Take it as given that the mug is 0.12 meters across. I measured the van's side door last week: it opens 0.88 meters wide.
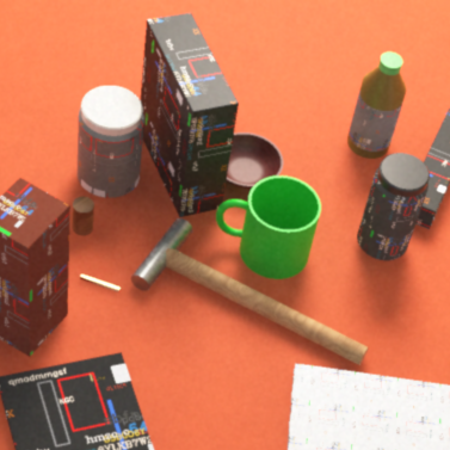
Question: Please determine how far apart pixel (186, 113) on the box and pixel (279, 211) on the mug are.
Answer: Straight line: 0.2 meters.

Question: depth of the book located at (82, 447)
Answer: That's 1.5 meters.

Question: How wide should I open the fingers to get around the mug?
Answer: 0.12 meters wide.

